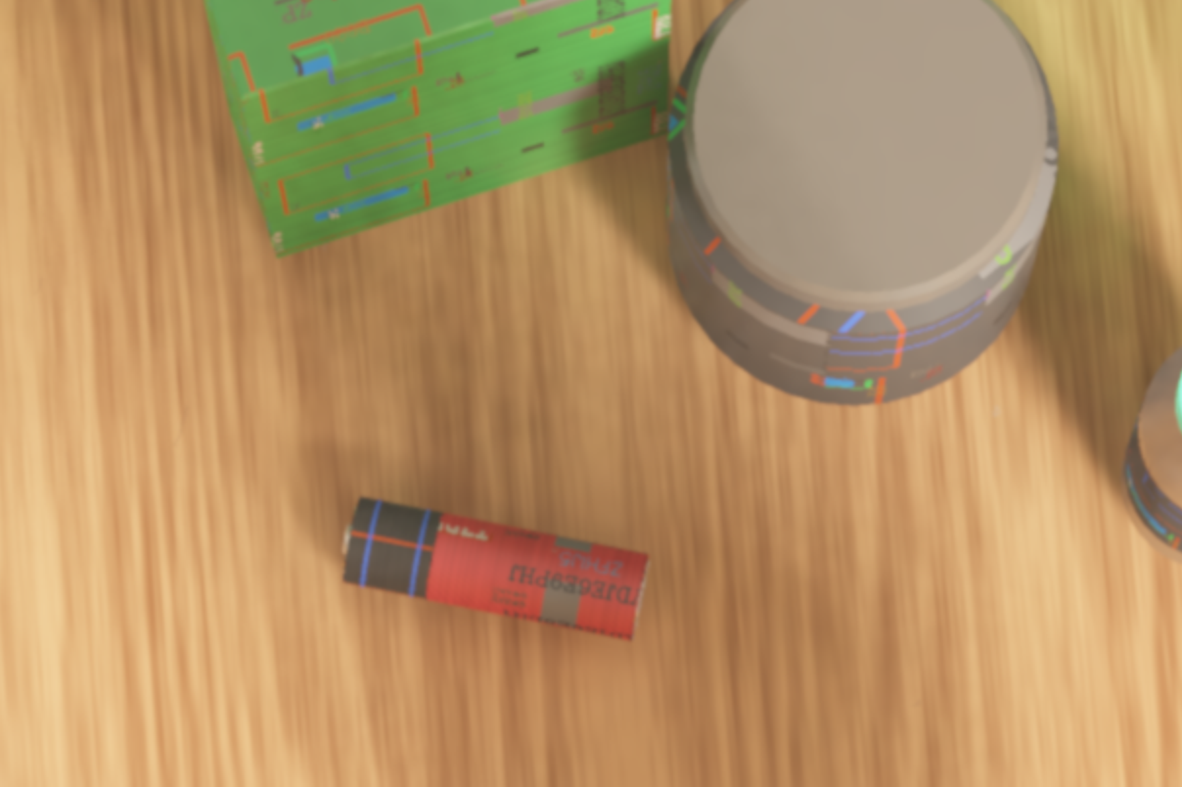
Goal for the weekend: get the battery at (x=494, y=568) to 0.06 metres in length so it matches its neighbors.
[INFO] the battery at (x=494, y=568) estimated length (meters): 0.07
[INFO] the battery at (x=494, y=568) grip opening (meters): 0.02
